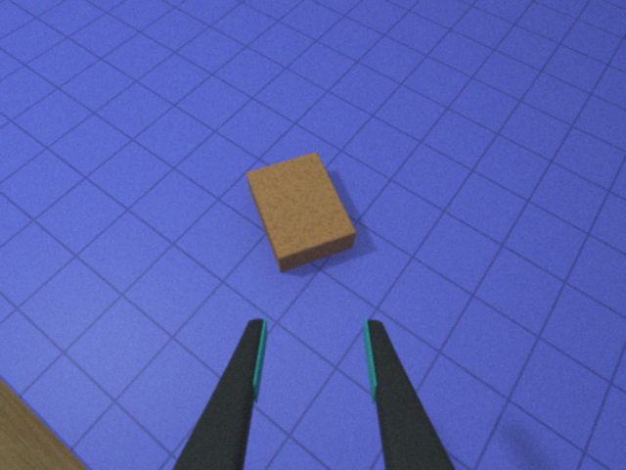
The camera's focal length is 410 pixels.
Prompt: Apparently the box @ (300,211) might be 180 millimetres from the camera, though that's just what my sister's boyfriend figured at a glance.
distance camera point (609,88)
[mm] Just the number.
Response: 347

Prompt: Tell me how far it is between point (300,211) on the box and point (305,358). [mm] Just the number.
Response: 89

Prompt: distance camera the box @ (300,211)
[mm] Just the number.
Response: 259

